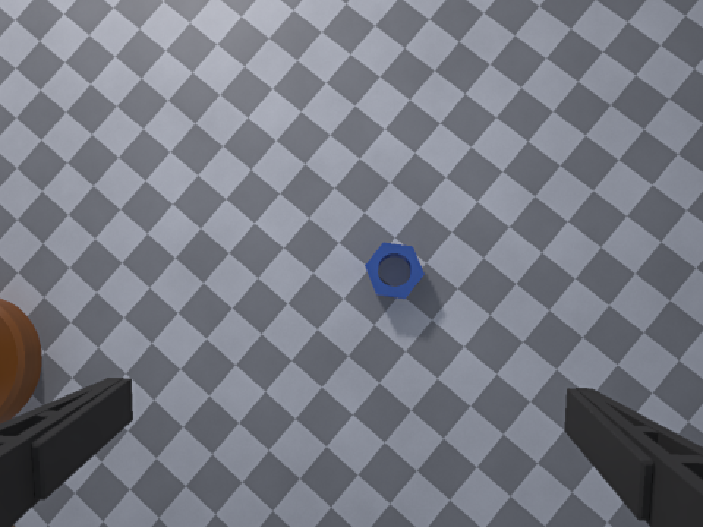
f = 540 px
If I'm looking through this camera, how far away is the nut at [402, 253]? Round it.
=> 34 cm
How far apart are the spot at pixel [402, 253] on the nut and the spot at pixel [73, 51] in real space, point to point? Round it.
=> 27 cm
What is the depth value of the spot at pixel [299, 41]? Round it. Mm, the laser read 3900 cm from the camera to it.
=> I think there's been a mix-up: it looks like 37 cm, not 3900 cm.
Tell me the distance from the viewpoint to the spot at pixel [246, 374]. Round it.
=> 35 cm
